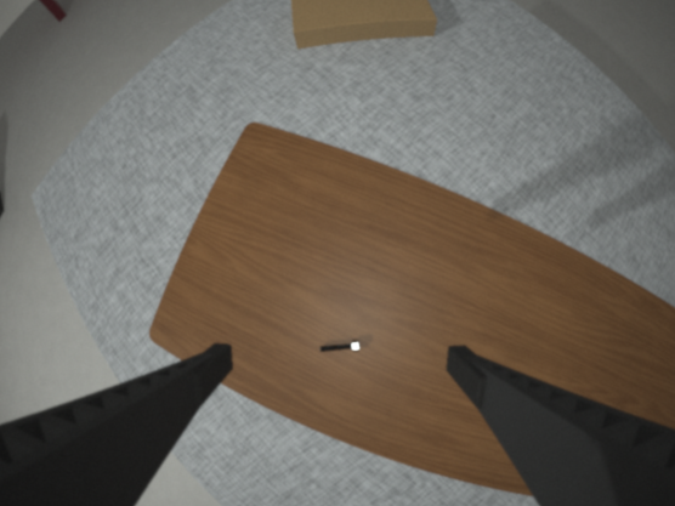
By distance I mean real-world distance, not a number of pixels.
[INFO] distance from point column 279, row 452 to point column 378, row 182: 23.1 centimeters.
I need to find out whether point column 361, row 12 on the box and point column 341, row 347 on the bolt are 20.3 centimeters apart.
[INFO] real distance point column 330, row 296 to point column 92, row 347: 125.4 centimeters.
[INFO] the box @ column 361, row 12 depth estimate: 27.4 centimeters.
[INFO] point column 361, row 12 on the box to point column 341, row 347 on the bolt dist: 31.1 centimeters.
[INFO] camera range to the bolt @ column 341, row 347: 23.8 centimeters.
